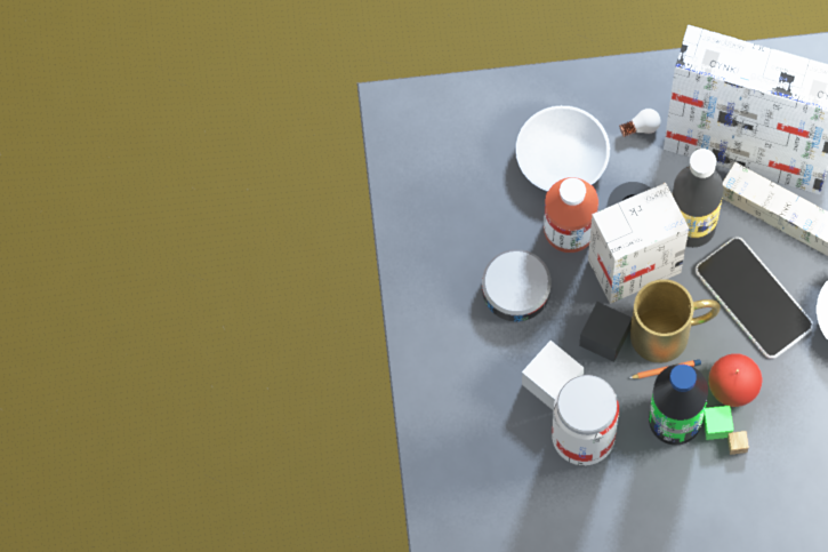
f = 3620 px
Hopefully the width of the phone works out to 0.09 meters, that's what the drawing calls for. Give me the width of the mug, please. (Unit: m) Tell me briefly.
In reality, the mug is 0.1 meters wide.
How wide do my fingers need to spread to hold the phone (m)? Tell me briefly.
The phone measures 0.07 meters across.
